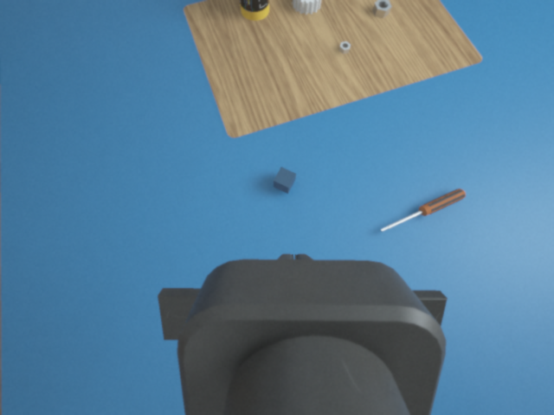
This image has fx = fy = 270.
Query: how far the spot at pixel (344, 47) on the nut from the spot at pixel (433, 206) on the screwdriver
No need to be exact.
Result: 0.29 meters
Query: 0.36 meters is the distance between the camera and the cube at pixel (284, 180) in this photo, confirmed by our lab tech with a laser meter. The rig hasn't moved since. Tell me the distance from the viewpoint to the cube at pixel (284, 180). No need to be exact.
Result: 0.36 meters
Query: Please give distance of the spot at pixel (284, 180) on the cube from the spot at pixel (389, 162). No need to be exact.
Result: 0.16 meters
